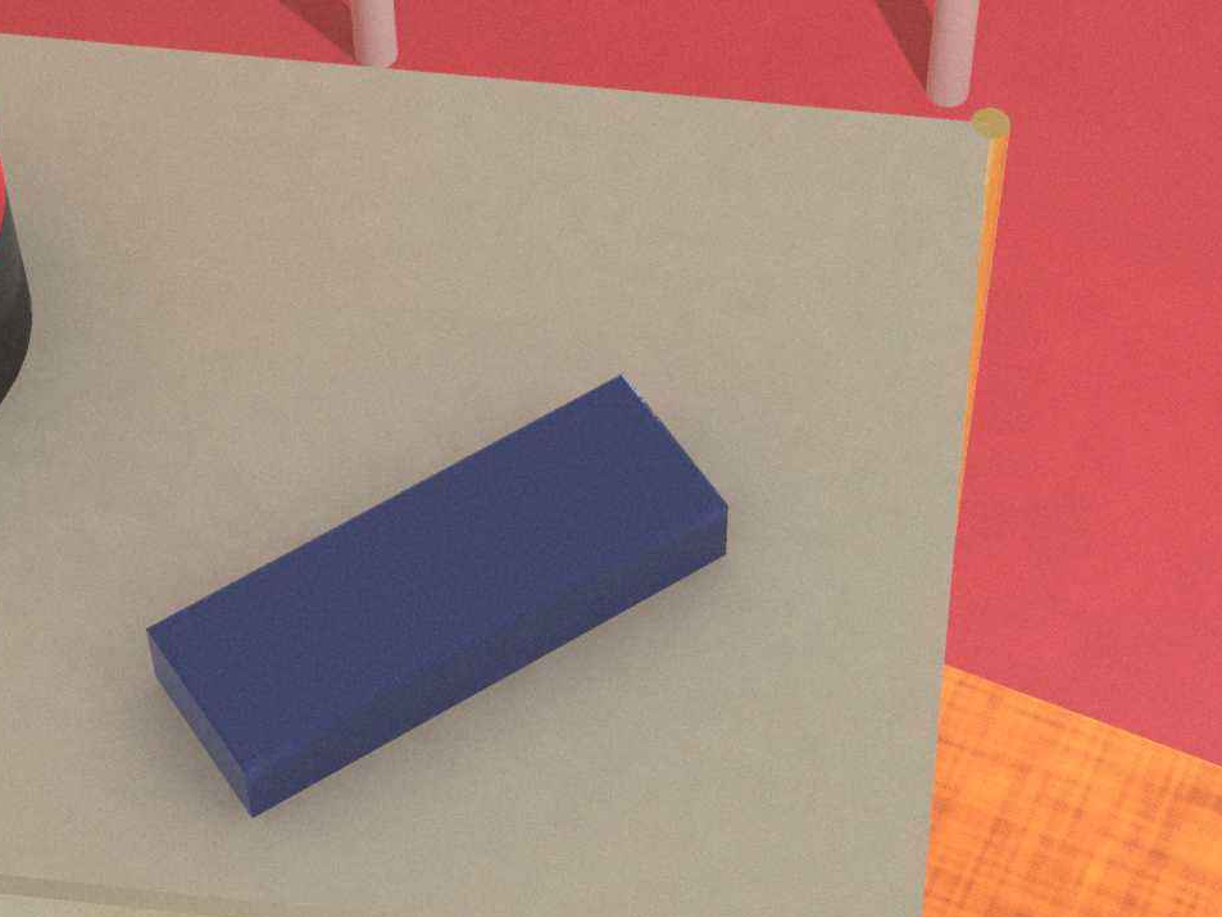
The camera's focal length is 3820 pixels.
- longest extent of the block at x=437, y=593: 108 mm
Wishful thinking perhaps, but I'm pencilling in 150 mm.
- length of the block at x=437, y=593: 108 mm
